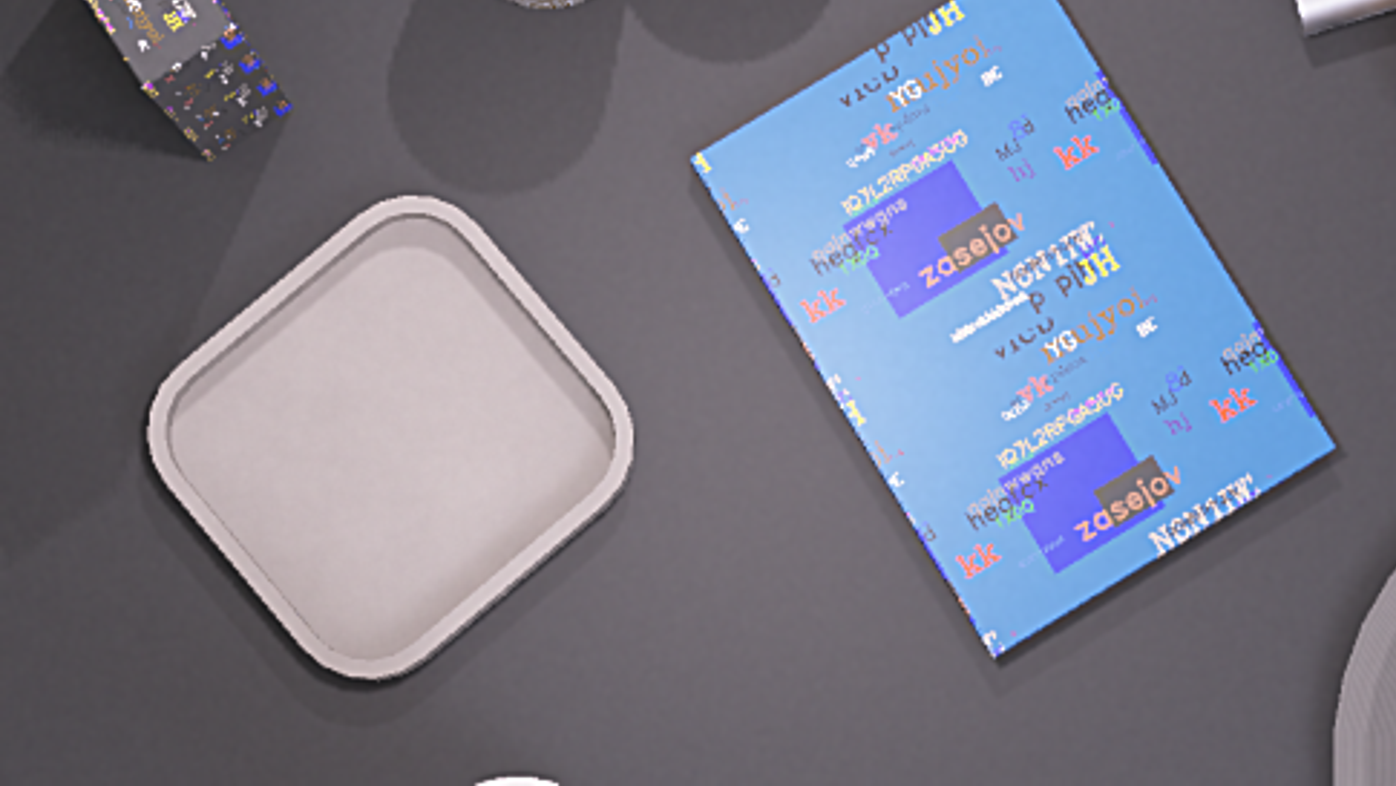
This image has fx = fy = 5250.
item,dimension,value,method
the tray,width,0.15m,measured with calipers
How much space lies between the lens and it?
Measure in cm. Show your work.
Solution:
Physical size = 15.0 cm (from the question)
Endpoints: (236, 568), (548, 308)
Size in the image = sqrt((548 - 236)^2 + (568 - 308)^2) = 406 px
Distance = focal length * physical size / size in the image = 5250 * 15.0 / 406 = 194.0 cm
